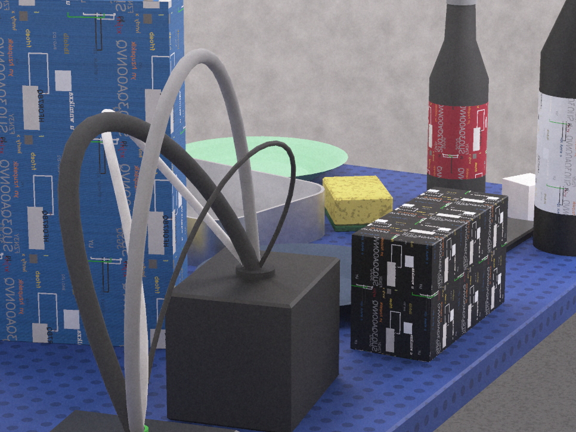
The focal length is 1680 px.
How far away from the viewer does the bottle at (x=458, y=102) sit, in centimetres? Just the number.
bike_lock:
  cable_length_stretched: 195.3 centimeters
167.4
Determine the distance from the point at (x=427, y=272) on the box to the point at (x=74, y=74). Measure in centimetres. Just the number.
30.8
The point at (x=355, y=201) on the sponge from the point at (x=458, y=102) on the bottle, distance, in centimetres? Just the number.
14.6
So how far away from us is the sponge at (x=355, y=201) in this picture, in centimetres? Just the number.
164.7
